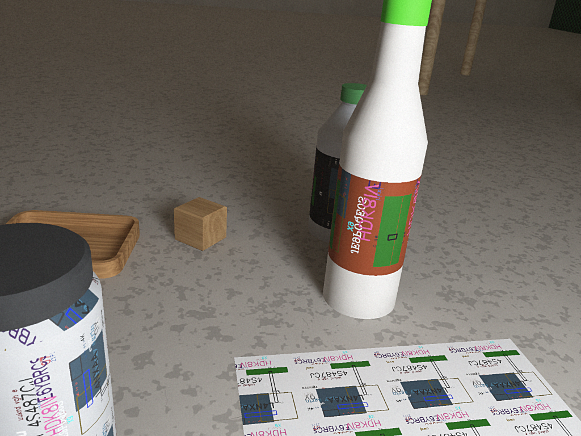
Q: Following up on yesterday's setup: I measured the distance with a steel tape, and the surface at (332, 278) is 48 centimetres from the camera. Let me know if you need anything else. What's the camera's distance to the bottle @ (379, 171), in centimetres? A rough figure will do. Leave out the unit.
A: 41
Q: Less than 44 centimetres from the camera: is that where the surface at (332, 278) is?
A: no
